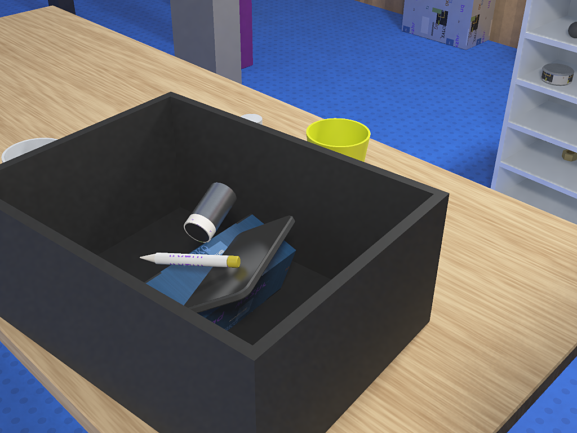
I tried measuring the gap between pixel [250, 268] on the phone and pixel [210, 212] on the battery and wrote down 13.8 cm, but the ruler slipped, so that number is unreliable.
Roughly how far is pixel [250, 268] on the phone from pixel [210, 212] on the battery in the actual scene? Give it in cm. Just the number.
12
